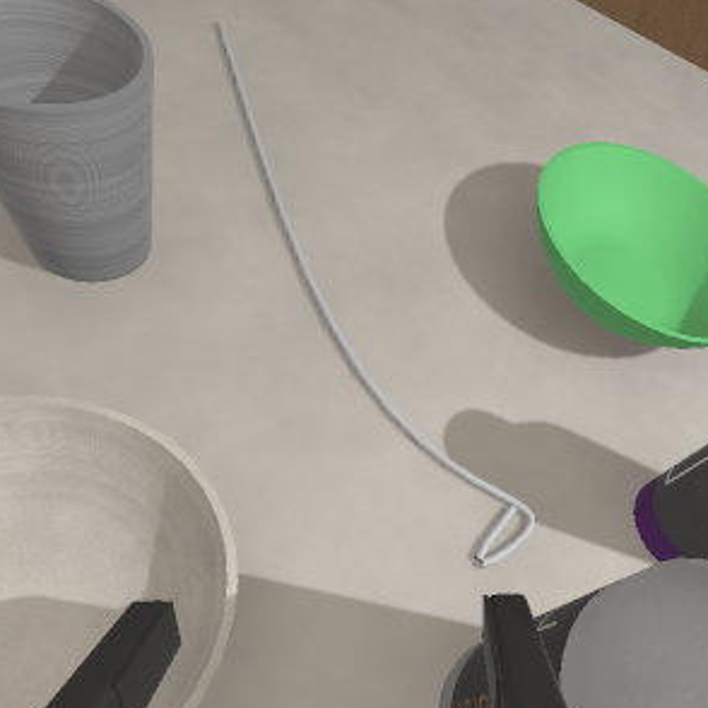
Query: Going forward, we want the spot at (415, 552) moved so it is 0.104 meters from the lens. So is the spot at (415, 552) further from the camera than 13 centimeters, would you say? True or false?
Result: True
